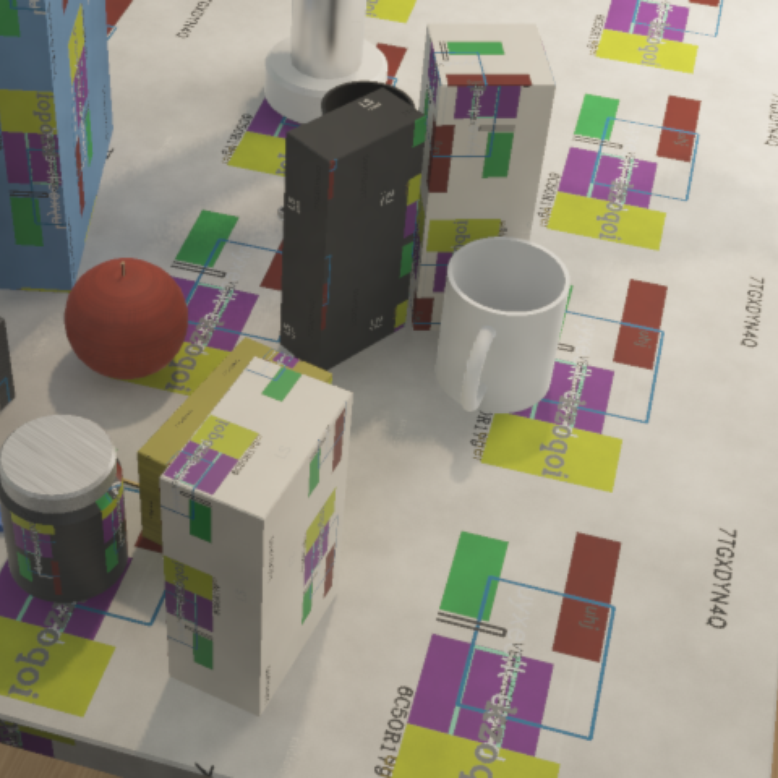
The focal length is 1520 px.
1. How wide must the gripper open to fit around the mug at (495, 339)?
3.1 inches.
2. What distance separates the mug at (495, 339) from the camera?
38.5 inches.
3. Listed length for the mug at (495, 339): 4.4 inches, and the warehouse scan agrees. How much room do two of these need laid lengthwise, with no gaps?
8.8 inches.
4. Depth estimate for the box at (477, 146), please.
36.4 inches.
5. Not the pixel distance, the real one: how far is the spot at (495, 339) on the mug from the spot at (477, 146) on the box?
4.6 inches.
